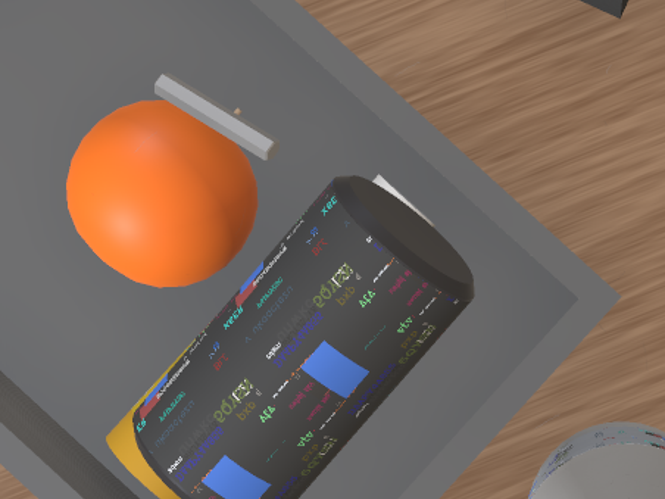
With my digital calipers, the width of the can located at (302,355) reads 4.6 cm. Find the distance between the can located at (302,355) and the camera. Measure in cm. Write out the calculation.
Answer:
Actual size = 4.6 cm (as stated)
Endpoints: (233, 298), (368, 416)
Size in the image = √((368 - 233)² + (416 - 298)²) = 179 px
Focal length ≈ 2270 px
Depth = focal length · actual size / size in the image = 2270 · 4.6 / 179 = 58.3 cm
